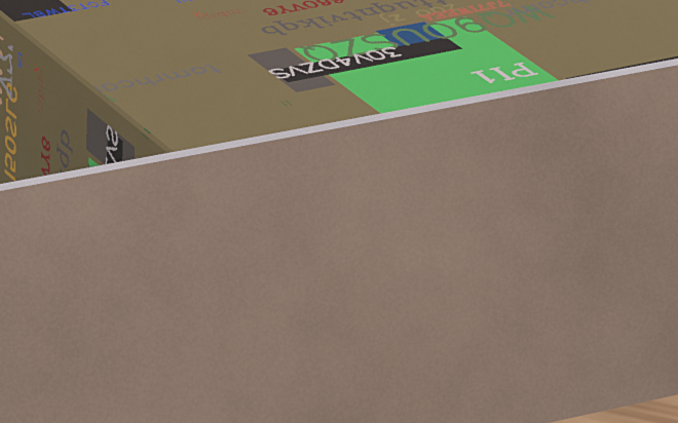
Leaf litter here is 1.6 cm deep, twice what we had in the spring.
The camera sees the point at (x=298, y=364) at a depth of 92 cm.
